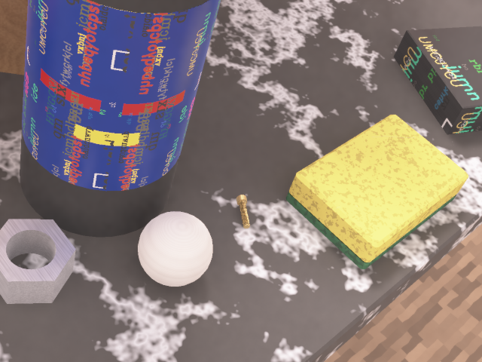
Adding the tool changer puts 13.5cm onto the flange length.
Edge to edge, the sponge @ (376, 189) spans 6.9cm.
